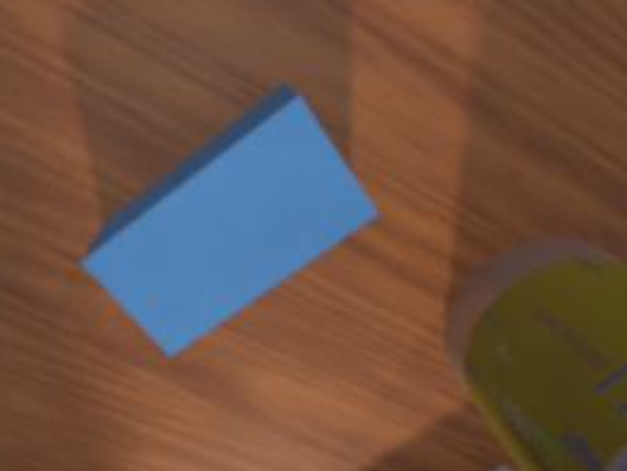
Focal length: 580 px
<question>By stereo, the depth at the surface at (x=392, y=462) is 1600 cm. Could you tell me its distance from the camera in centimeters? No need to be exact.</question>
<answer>Roughly 19 cm. The 1600 cm figure must have the wrong number or unit.</answer>
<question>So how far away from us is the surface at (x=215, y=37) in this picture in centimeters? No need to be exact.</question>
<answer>14 cm</answer>
